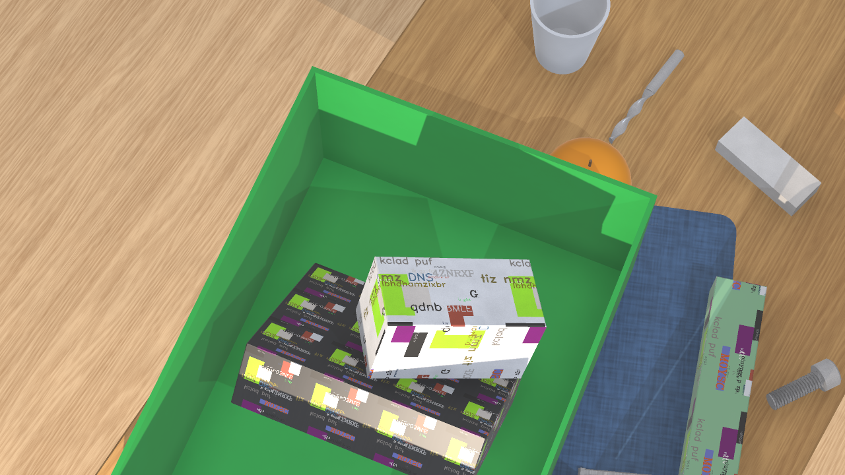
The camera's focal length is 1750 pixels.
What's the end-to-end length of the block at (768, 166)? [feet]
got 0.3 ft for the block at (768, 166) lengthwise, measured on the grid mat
0.3 ft
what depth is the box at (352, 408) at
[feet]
4.3 ft
